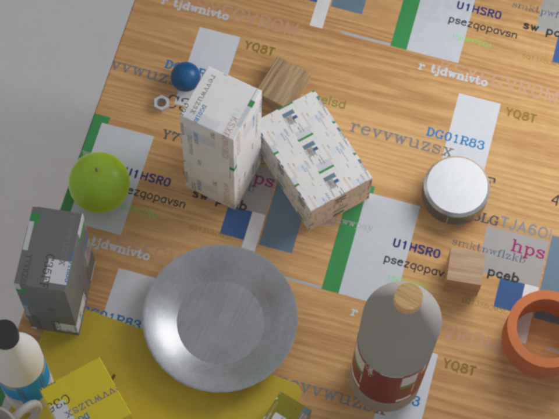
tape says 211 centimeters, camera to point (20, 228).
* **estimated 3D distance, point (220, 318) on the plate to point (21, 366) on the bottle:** 21 centimeters.
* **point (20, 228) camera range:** 211 centimeters.
